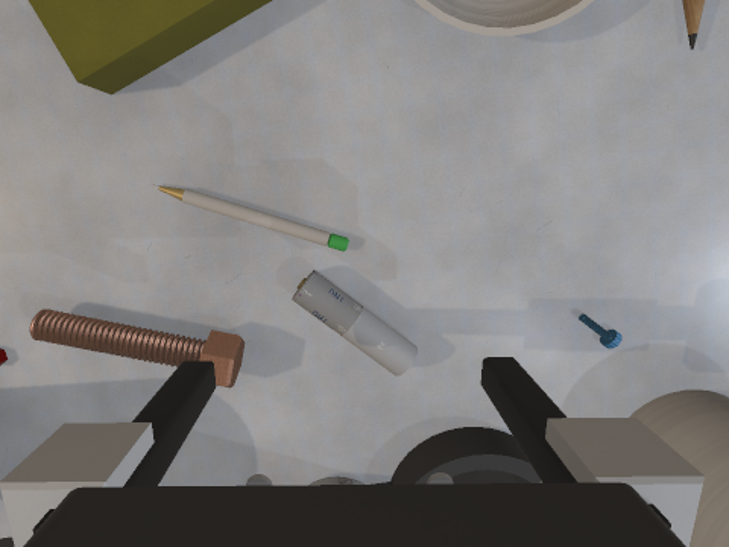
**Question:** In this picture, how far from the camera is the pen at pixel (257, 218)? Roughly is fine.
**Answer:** around 20 cm

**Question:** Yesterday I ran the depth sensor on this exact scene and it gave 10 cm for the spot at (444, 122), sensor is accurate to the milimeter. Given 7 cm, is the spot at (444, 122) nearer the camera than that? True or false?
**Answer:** false

